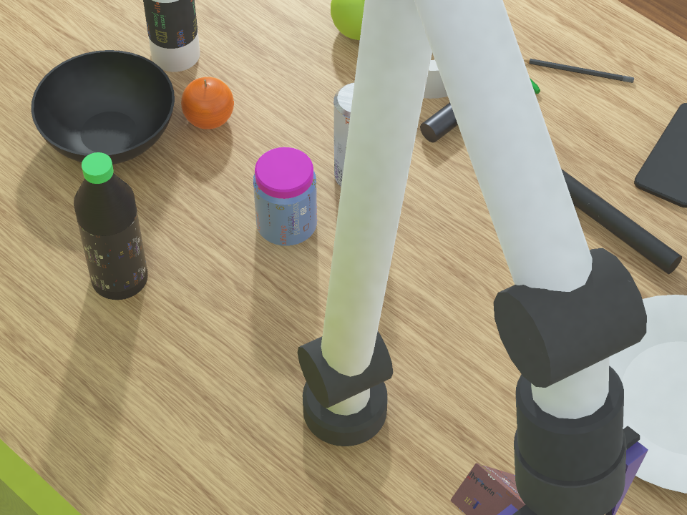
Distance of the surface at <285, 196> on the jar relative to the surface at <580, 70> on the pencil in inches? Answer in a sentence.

That's roughly 17.5 in.

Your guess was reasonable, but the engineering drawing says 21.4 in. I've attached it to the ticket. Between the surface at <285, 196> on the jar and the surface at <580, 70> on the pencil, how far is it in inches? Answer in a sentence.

I get 21.4 in.

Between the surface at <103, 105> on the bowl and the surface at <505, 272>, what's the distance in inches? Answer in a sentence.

I get 25.1 in.

